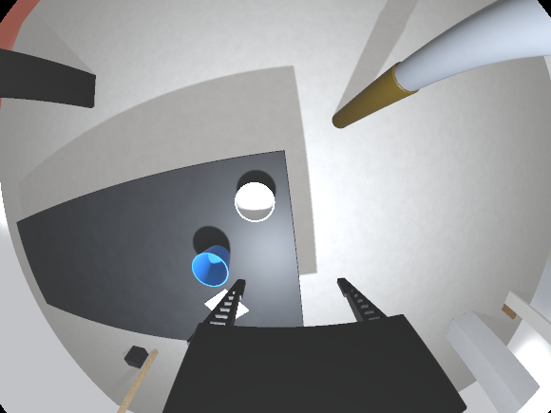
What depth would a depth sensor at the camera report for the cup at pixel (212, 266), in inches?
Around 20 inches
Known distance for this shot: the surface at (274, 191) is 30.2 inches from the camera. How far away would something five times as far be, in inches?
151 inches
